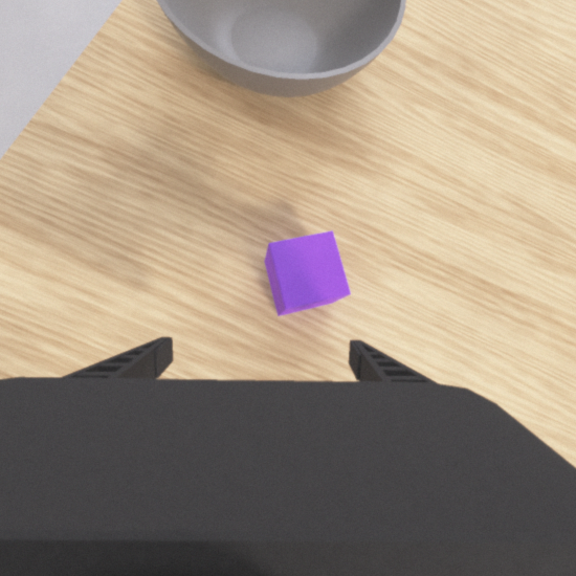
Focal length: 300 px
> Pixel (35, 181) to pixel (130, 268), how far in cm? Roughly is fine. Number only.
7
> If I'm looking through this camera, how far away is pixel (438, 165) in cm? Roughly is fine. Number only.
20
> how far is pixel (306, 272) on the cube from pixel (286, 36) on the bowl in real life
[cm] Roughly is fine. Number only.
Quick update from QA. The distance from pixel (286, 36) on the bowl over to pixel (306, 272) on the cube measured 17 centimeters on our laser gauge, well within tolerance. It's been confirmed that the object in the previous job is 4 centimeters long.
17
